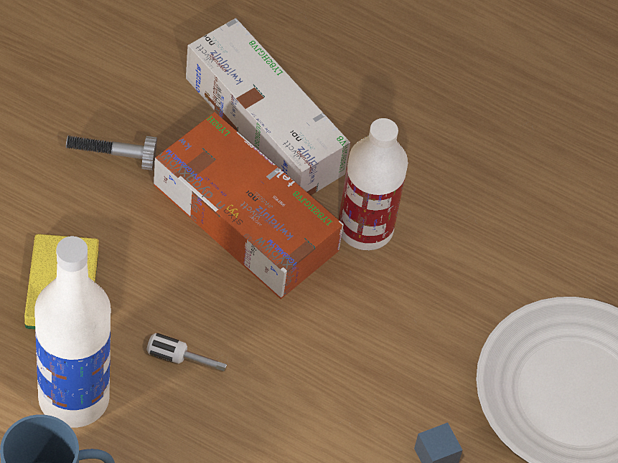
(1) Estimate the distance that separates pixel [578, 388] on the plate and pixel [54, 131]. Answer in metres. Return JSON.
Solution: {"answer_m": 0.67}
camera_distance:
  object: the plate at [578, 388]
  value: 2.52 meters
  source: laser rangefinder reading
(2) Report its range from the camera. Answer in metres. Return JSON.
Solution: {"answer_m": 2.52}
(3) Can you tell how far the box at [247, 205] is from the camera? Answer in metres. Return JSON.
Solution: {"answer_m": 2.55}
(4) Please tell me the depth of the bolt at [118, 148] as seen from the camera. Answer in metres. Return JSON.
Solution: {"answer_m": 2.61}
